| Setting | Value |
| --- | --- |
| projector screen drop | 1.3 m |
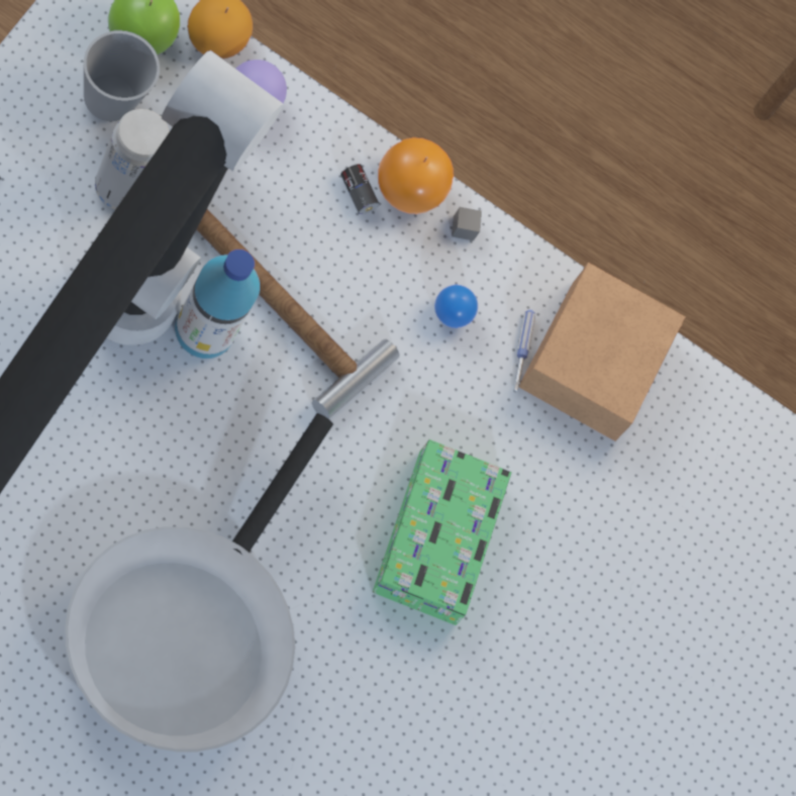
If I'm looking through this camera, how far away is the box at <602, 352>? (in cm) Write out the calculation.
Actual size ≈ 12.6 cm
Edge pixels: (550, 325), (654, 379)
Size in the image = √((654 − 550)² + (379 − 325)²) = 117 px
Focal length ≈ 3060 px
Depth = focal length × actual size / size in the image = 3060 × 12.6 / 117 = 329.5 cm
